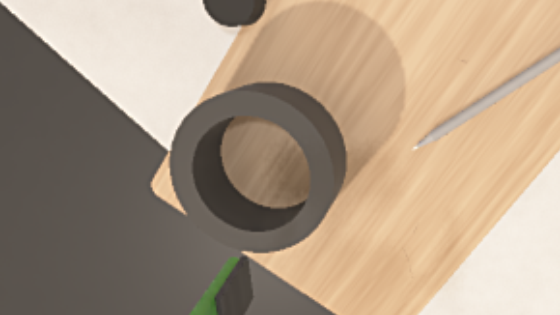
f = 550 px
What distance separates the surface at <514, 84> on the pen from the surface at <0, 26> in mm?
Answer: I get 1360 mm.
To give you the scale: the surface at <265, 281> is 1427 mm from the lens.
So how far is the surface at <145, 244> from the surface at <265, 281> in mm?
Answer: It comes to 315 mm.
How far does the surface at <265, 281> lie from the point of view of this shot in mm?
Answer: 1427 mm from the camera.
